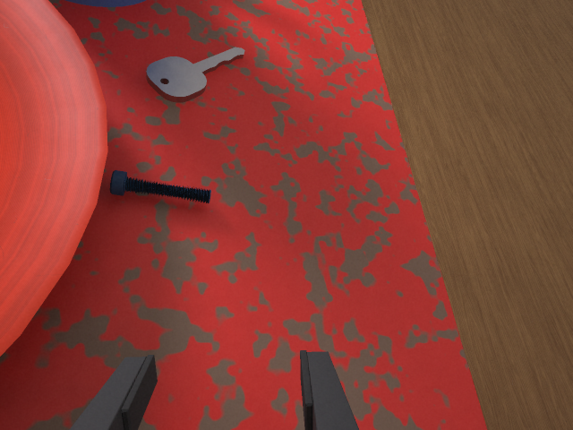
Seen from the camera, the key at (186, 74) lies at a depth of 19.9cm.
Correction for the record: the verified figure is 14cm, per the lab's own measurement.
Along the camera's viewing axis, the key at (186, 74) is 14cm out.
